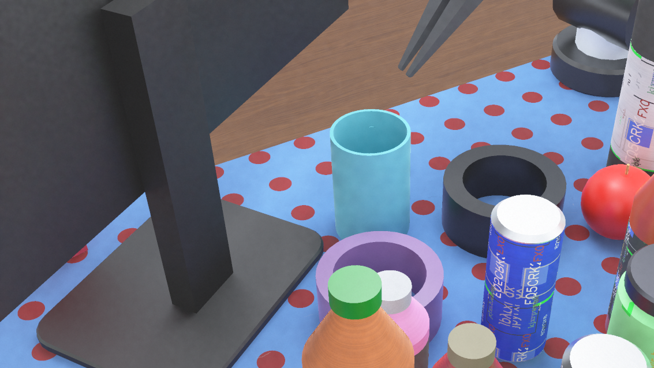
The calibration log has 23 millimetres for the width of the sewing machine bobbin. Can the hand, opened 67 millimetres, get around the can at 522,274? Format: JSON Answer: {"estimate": true}
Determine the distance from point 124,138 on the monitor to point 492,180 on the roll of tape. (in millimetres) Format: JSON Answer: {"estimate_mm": 366}
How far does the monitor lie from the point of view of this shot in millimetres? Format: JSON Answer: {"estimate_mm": 626}
